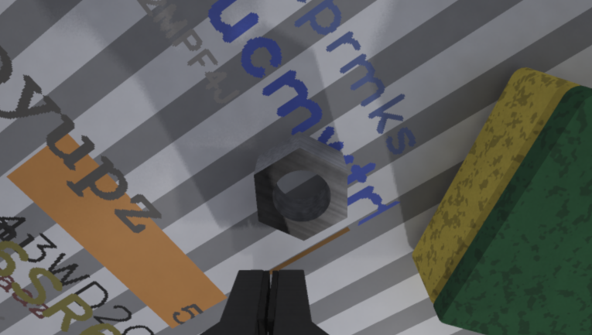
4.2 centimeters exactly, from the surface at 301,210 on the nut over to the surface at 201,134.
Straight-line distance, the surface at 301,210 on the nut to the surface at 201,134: 4.2 centimeters.
